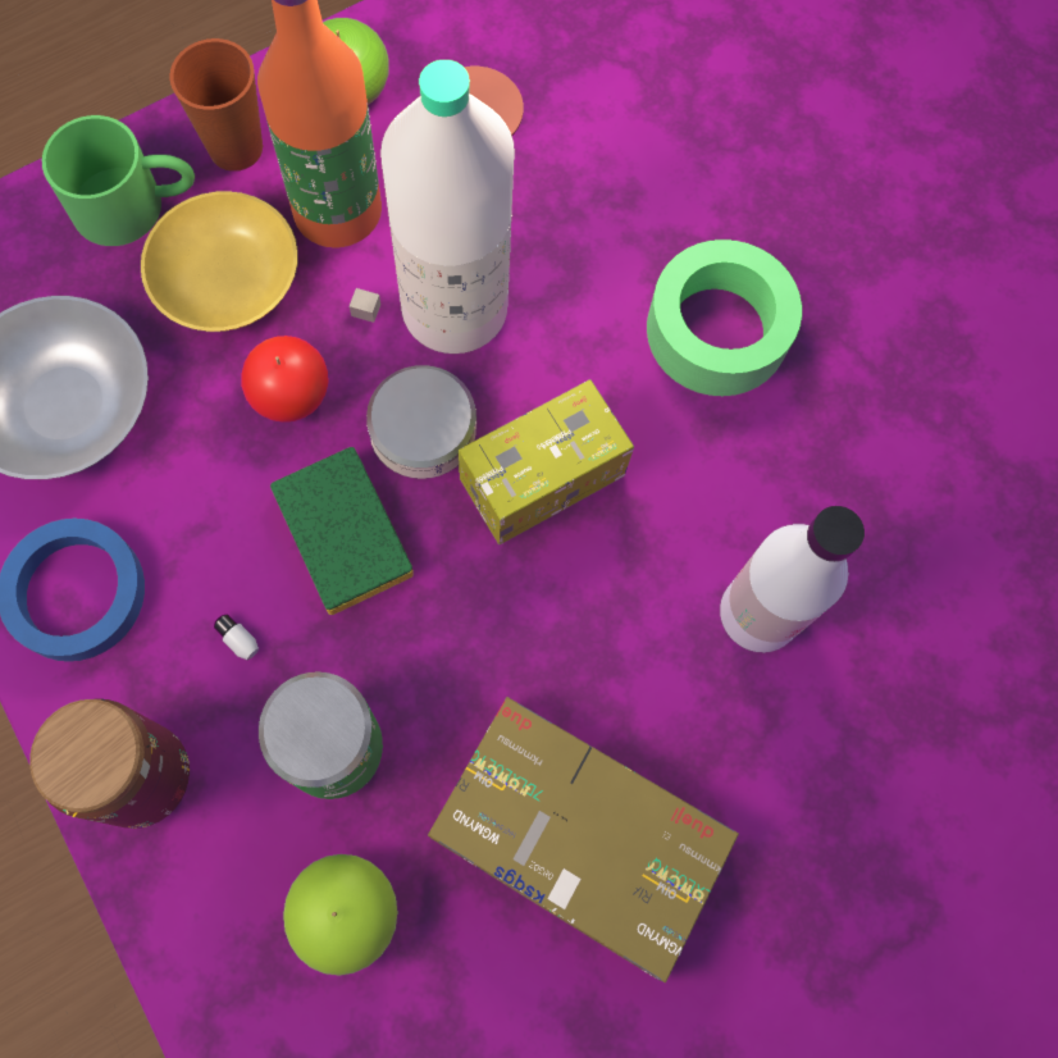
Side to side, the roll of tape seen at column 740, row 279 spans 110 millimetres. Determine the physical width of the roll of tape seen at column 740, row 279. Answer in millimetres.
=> 110 millimetres
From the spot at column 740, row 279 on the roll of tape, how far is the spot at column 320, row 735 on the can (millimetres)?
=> 482 millimetres
